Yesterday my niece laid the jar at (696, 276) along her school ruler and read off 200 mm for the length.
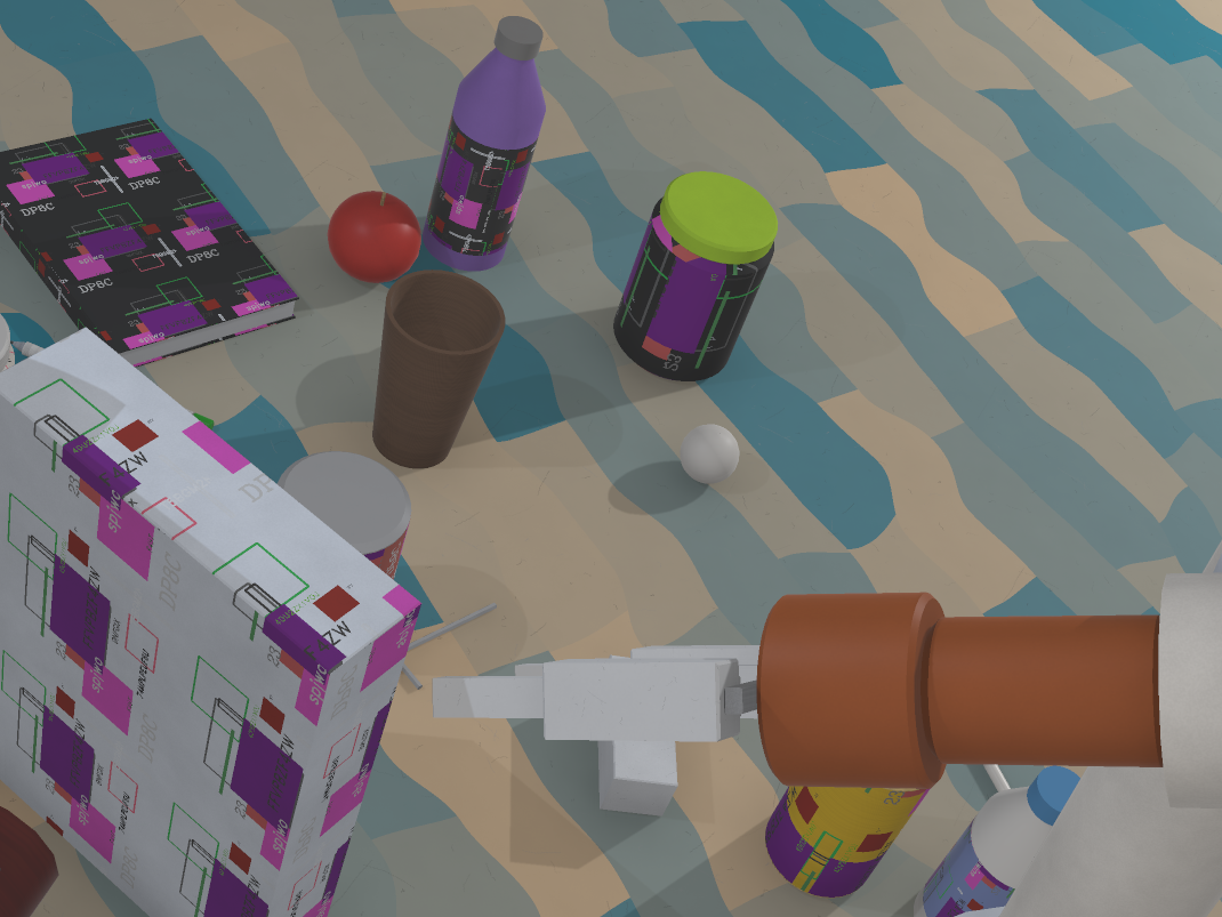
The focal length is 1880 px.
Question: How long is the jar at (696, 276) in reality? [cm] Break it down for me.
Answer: Real size = 20.0 cm (your figure)
No estimate is needed, so the answer is 20.0 cm.
